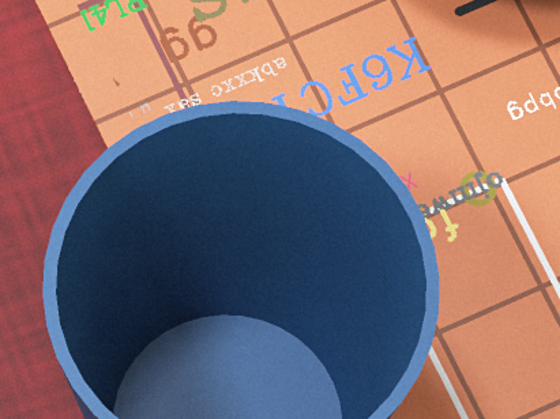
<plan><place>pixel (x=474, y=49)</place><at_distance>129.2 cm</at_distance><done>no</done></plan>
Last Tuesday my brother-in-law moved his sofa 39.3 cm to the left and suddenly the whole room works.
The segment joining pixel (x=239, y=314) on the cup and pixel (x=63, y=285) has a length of 10.8 cm.
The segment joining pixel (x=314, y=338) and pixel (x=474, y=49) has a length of 9.2 cm.
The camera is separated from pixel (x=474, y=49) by 121.8 cm.
